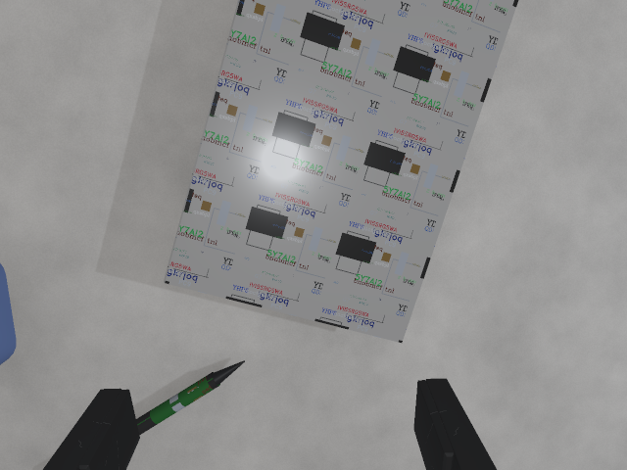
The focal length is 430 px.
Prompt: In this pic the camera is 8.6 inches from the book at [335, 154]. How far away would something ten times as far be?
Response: 86 inches

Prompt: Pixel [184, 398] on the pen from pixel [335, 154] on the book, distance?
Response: ~6.2 inches

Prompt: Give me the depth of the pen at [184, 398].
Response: ~9.5 inches

